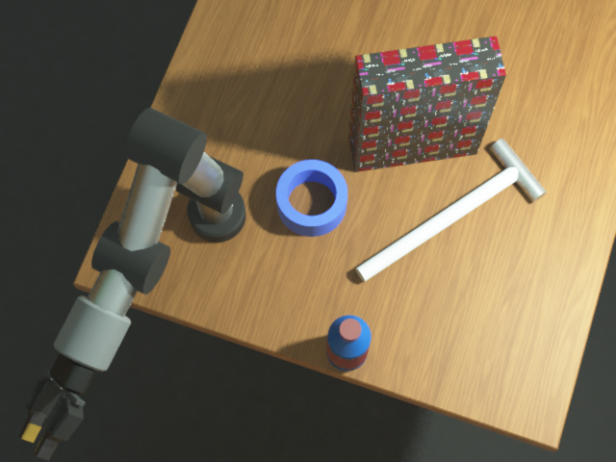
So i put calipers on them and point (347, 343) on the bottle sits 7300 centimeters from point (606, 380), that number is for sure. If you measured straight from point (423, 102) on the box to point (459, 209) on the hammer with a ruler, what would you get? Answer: 23 centimeters
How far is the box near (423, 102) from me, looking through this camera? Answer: 152 centimeters
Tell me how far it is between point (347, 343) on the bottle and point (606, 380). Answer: About 120 centimeters, going by the photo. Is 7300 centimeters a typo?
